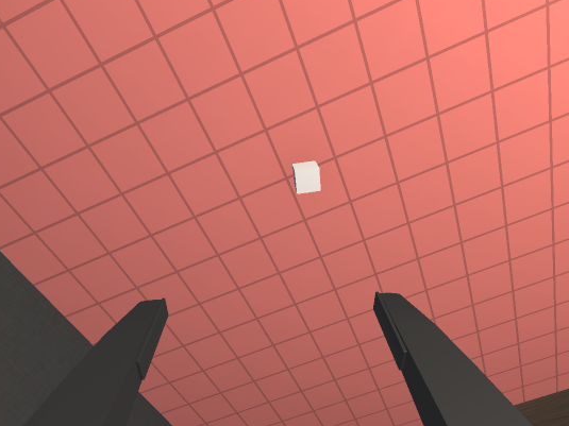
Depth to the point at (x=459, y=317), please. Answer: ~49.8 cm
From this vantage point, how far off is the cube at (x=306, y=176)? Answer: ~35.4 cm
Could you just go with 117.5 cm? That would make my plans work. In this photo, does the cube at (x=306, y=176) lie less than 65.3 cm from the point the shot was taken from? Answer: Yes
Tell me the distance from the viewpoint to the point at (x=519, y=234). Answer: ~44.1 cm
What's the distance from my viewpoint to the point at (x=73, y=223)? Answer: ~38.2 cm
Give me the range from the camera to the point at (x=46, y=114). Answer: ~33 cm
